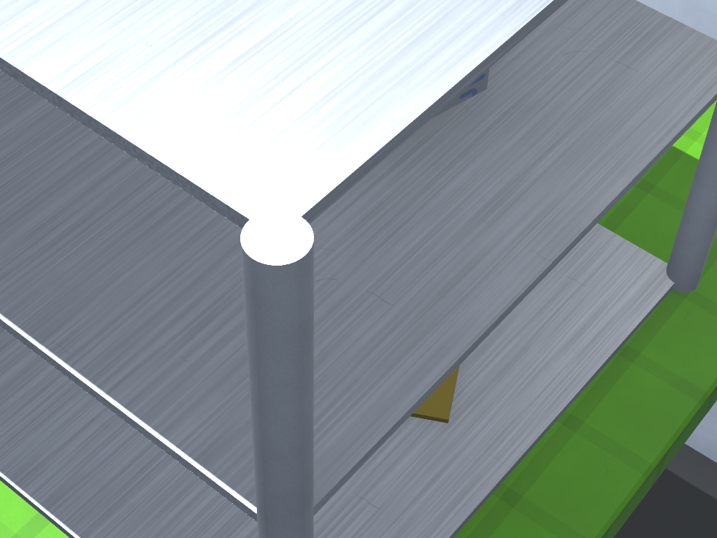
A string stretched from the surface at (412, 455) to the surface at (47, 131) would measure 22 cm.
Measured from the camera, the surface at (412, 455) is 64 cm away.
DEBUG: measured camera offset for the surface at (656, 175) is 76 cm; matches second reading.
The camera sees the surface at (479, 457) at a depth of 63 cm.
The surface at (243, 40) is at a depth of 38 cm.
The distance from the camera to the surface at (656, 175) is 76 cm.
